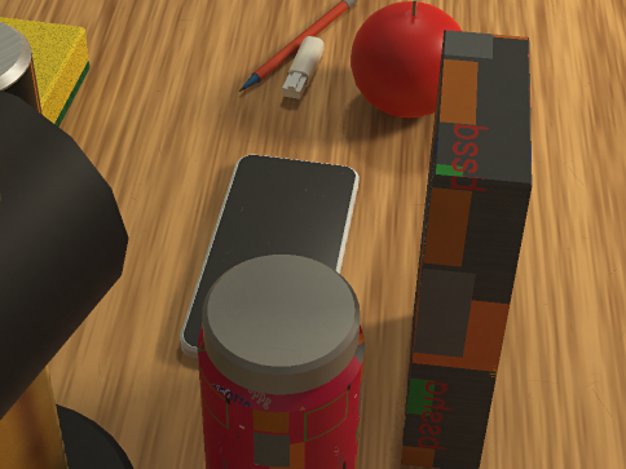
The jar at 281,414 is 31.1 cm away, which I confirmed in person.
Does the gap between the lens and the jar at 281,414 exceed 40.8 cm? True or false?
false
